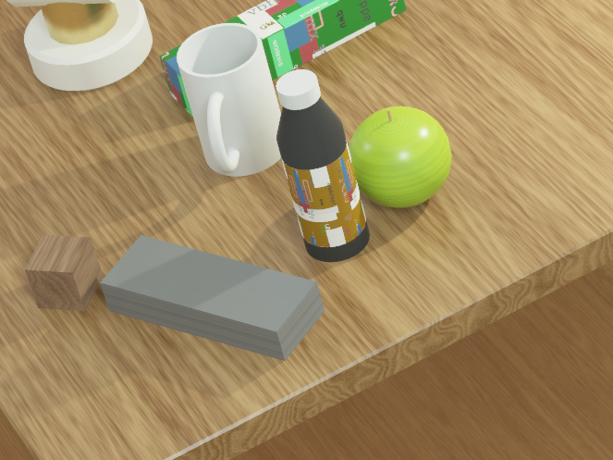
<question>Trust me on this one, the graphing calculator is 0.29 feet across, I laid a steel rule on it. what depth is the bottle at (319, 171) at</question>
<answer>Maybe 7 feet.</answer>
